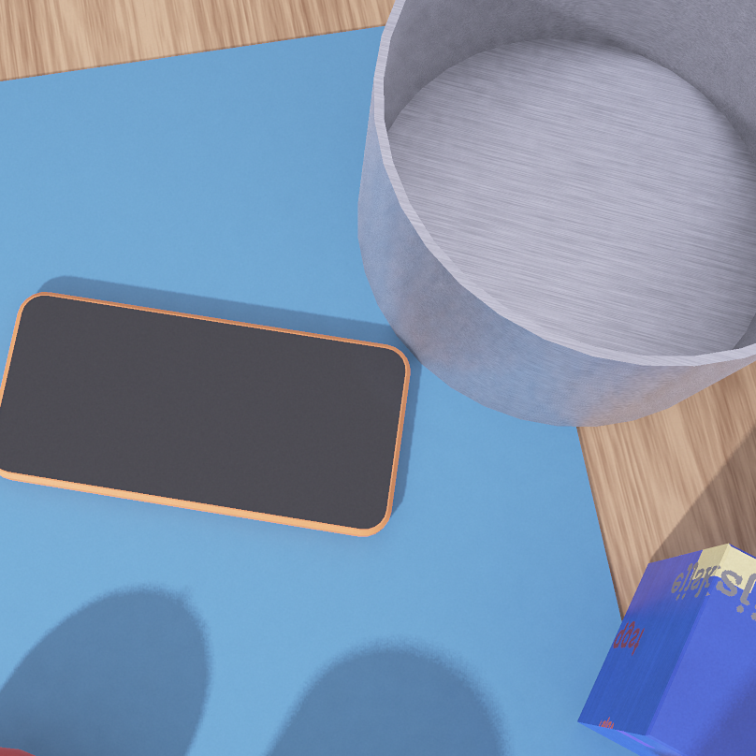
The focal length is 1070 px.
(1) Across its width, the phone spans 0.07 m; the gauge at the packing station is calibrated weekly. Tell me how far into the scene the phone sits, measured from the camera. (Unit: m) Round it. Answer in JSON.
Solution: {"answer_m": 0.38}
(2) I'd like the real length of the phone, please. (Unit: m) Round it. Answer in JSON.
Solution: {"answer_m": 0.15}
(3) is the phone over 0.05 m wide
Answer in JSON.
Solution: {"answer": true}
